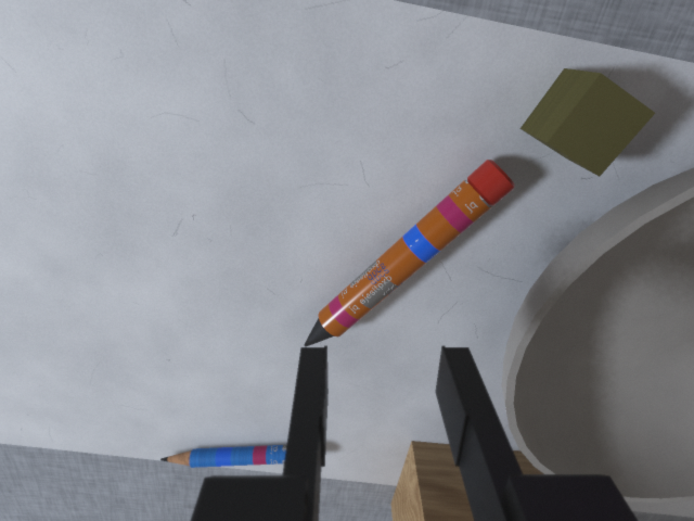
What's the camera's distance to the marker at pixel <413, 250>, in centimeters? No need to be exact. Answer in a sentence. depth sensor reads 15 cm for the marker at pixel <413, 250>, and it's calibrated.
You said it's 15 cm.
